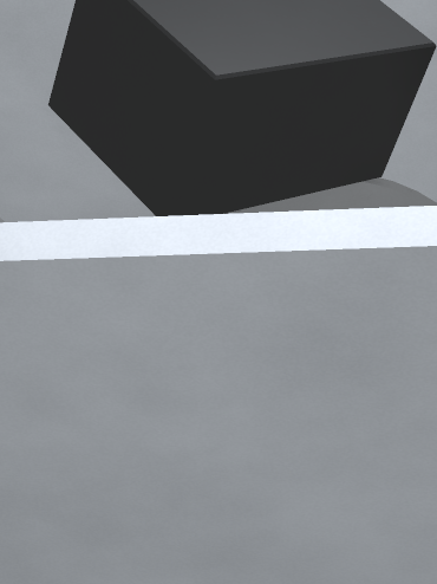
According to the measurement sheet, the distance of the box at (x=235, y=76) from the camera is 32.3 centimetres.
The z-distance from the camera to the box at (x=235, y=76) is 32.3 centimetres.
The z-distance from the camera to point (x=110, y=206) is 50.8 centimetres.
